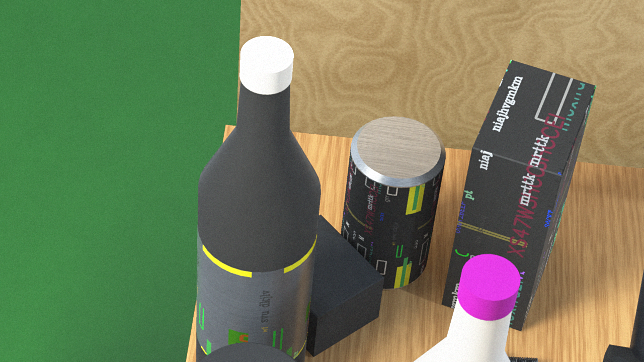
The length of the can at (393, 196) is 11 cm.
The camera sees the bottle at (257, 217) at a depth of 95 cm.
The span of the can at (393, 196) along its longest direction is 11 cm.
